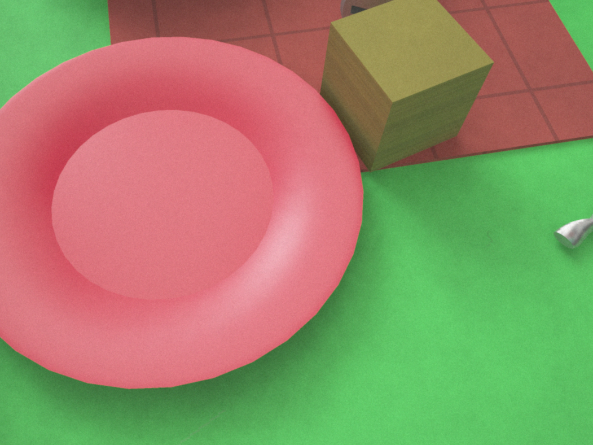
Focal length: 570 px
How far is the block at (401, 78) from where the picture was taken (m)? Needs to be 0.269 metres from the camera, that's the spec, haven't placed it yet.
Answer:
0.226 metres
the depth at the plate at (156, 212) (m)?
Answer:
0.24 metres
